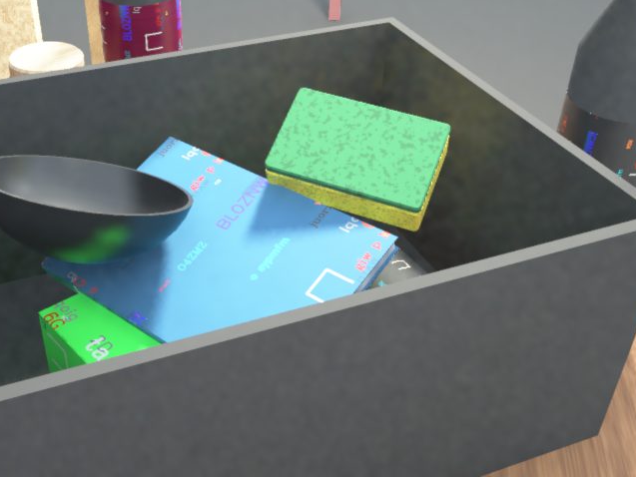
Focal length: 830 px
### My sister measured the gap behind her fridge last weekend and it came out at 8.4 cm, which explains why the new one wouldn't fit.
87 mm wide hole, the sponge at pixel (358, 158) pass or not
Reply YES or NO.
YES

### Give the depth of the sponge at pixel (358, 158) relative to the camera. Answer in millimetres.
527 mm

